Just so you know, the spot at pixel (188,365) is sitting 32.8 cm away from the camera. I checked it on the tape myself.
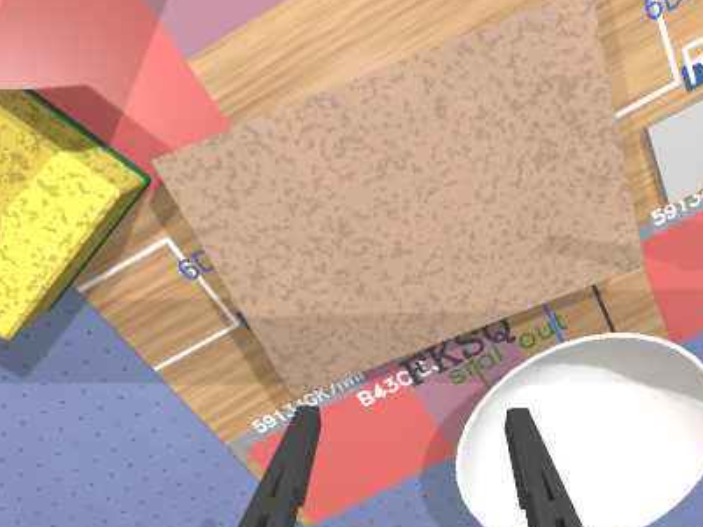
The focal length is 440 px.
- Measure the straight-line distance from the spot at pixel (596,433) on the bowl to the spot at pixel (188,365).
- 31.4 cm
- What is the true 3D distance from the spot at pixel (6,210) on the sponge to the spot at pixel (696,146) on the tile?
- It comes to 39.1 cm.
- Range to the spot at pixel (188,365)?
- The depth is 32.8 cm.
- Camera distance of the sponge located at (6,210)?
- It's 24.9 cm away.
